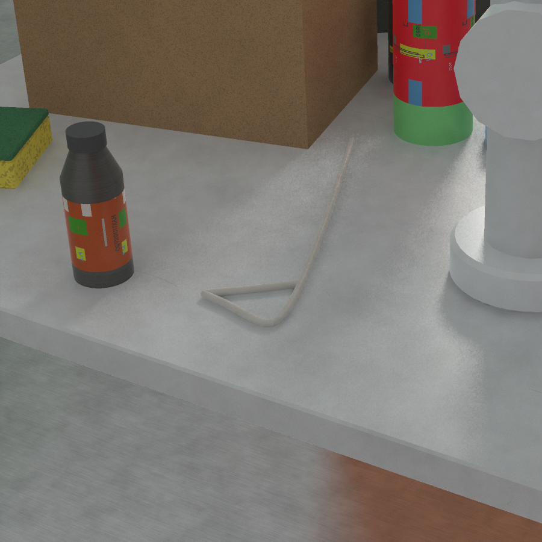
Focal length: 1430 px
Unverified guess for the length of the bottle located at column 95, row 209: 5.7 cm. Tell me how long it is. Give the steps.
Distance ≈ 111.2 cm
Opposite edges: (84, 122), (105, 287)
Apparent size = sqrt((105 - 84)^2 + (287 - 122)^2) = 166 px
Real size = distance * apparent size / focal length = 111.2 * 166 / 1430 = 12.9 cm
